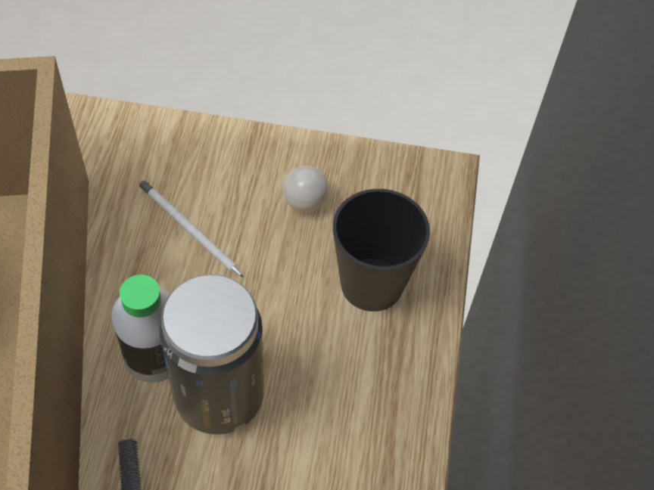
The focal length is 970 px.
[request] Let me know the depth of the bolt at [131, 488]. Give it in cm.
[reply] 73.7 centimetres.
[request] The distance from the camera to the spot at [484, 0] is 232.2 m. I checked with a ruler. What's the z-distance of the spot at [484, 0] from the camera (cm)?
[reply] That 232.2 m doesn't fit this picture. I'd estimate 232.2 centimetres.
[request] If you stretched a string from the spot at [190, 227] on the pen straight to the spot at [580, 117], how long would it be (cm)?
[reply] 36.5 centimetres.
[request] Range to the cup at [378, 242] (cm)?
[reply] 85.9 centimetres.
